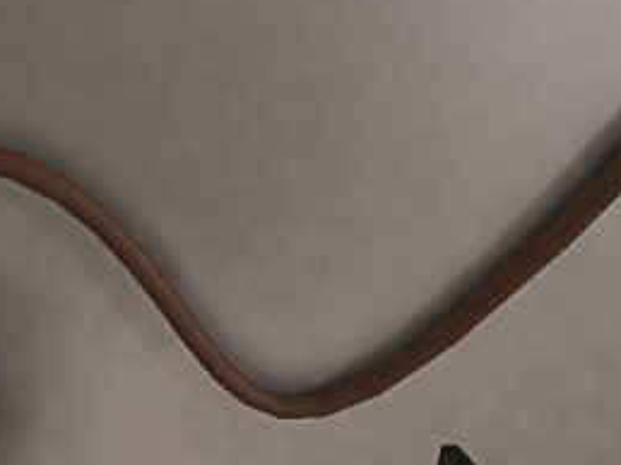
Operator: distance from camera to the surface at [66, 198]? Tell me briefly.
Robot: 13.6 cm or so.
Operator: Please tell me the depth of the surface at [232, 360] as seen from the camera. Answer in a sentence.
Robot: The surface at [232, 360] sits about 17.7 cm away.
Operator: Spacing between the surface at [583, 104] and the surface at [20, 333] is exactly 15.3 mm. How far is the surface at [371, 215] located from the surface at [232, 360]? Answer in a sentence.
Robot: That's roughly 5.7 cm.
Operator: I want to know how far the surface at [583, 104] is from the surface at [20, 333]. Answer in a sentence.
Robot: That 15.3 mm doesn't fit this picture. I'd estimate 15.3 cm.
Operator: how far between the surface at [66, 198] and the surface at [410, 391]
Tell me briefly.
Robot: ~11.9 cm
